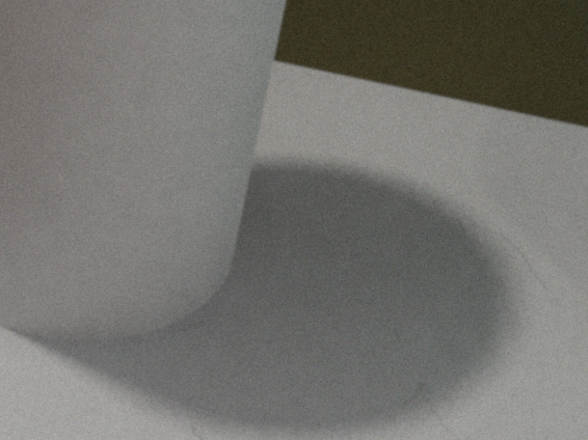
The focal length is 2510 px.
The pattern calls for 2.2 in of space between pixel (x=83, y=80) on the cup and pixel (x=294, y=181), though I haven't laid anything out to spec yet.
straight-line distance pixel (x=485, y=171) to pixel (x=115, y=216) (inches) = 4.2
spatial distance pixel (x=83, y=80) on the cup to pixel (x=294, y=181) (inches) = 4.1
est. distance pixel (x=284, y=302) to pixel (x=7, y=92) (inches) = 3.4
